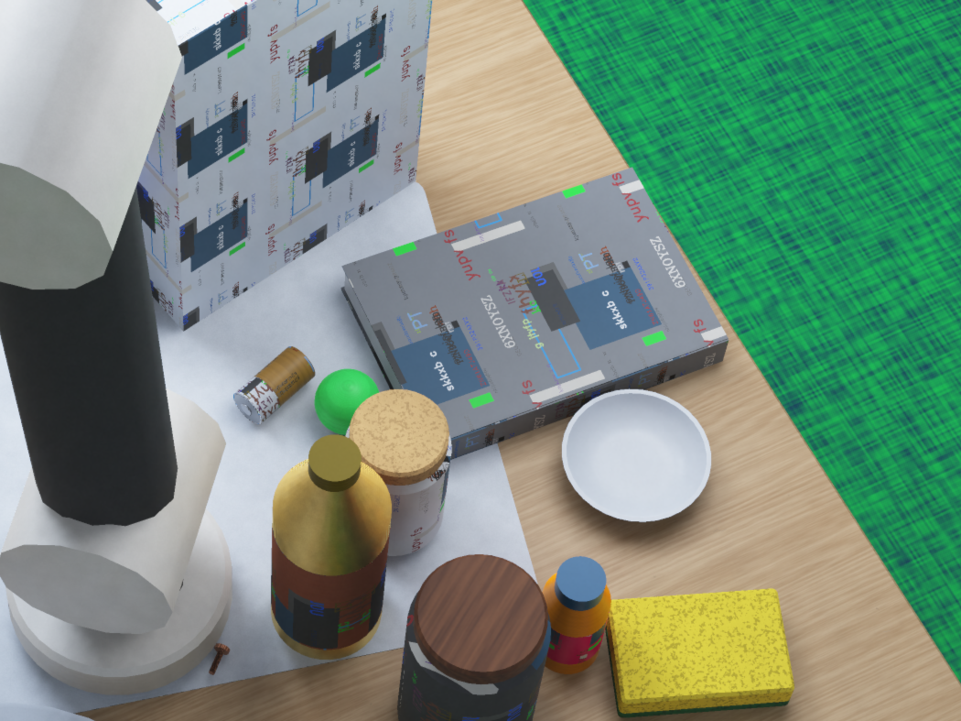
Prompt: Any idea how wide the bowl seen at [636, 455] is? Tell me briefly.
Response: Measured across, the bowl seen at [636, 455] comes to 0.1 m.

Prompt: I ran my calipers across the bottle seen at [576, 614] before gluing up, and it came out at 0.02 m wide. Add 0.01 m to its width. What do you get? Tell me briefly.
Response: Going by the figure you gave, it's 0.03 m.

